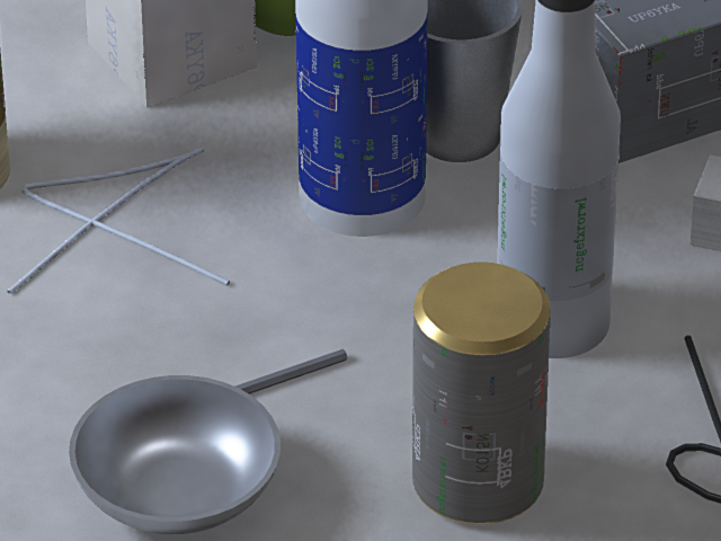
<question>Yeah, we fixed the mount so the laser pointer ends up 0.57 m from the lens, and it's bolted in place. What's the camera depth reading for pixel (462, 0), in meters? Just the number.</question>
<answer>2.1</answer>
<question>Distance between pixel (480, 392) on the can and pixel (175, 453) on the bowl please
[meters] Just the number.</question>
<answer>0.2</answer>
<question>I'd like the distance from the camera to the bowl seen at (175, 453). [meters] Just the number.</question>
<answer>1.9</answer>
